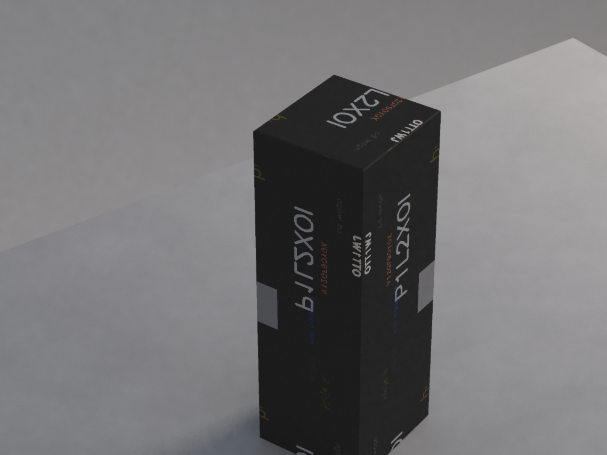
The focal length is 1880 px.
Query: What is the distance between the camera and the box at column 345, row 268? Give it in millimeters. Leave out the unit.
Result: 979
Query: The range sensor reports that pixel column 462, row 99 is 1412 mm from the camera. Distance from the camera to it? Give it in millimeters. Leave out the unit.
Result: 1412
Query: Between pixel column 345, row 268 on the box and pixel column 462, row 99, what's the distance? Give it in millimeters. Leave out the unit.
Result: 459
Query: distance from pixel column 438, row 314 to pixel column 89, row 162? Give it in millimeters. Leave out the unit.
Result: 1551
